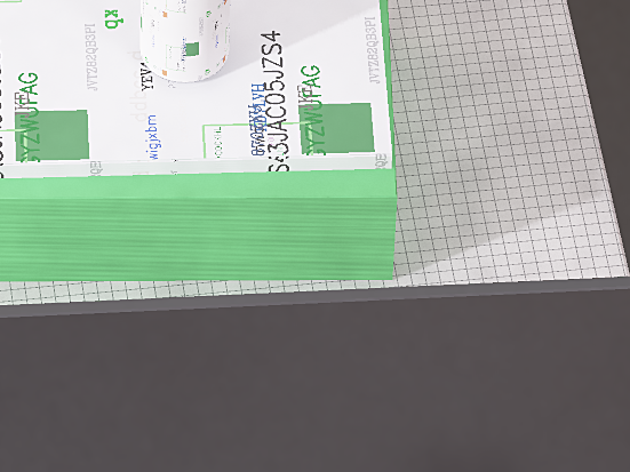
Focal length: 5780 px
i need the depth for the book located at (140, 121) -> About 343 cm
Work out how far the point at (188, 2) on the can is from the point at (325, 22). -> About 12 cm
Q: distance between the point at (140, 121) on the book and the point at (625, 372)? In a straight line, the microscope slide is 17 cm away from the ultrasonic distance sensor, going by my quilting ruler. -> About 57 cm
